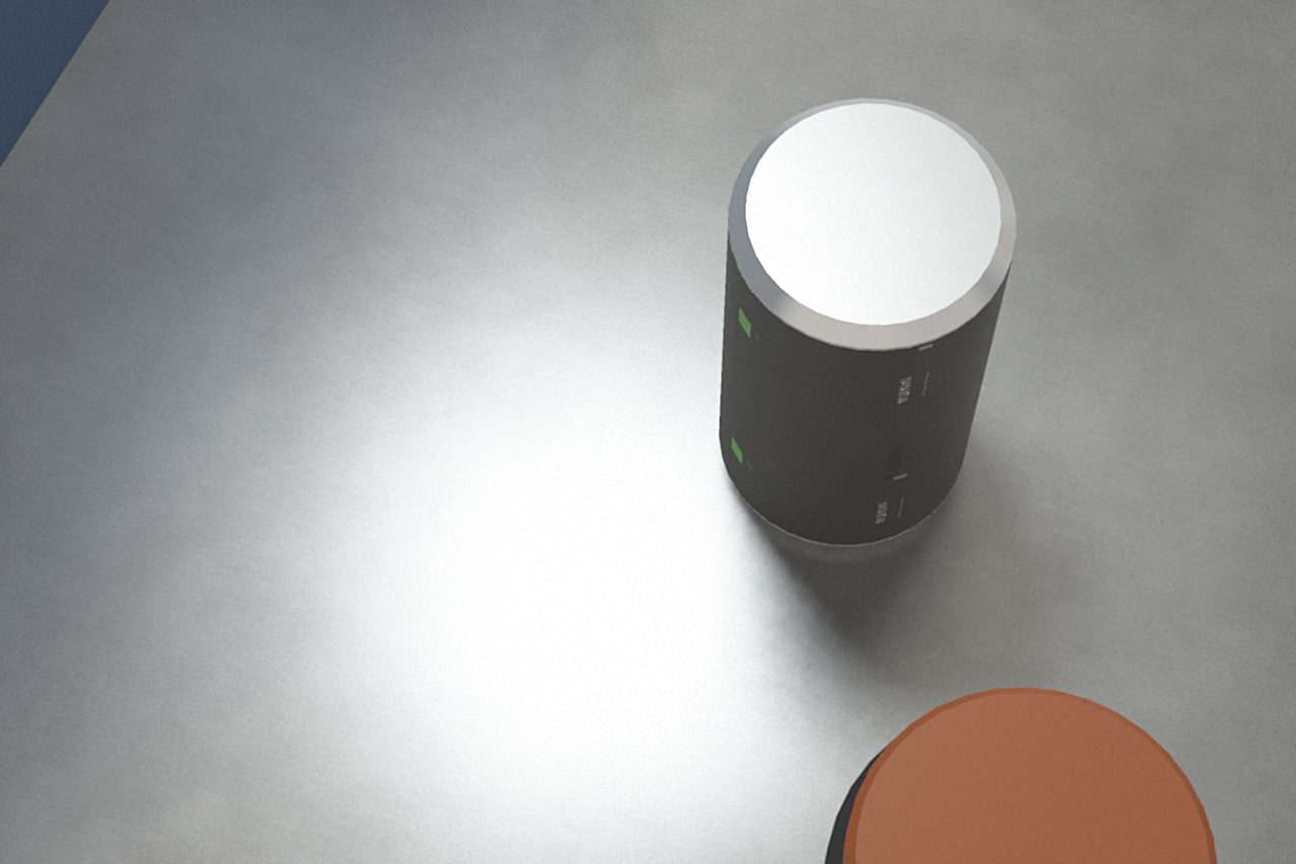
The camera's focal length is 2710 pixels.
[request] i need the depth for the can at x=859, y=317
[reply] about 60.5 centimeters
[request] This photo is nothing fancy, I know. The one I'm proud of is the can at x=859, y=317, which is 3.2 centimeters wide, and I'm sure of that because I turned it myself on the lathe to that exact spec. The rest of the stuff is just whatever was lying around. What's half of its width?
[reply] 1.6 centimeters
